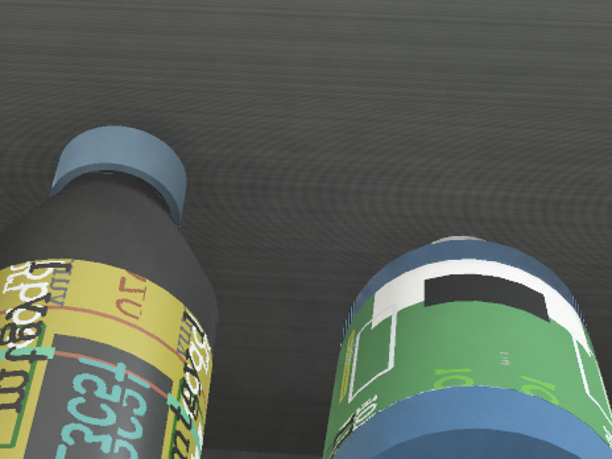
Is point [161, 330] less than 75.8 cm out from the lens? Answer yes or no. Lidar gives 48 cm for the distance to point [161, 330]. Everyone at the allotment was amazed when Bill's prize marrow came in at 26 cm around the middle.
Yes.

